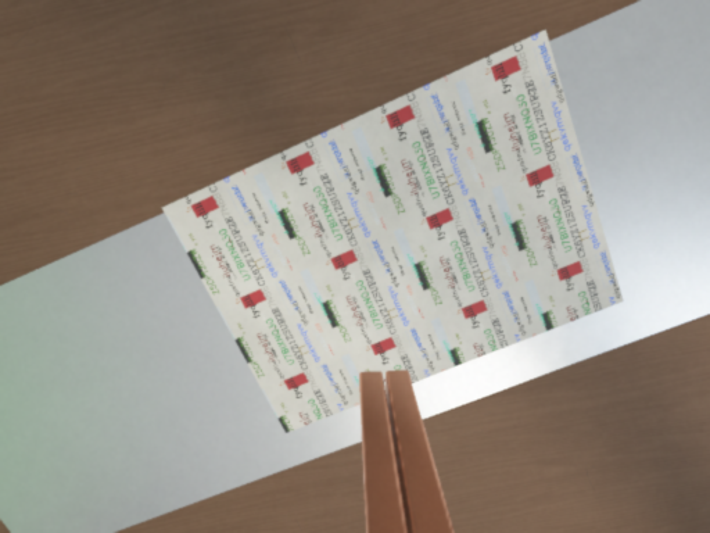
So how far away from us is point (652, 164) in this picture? Maybe 0.282 m.
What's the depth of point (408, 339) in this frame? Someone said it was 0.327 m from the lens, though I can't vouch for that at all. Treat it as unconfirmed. Depth: 0.313 m.
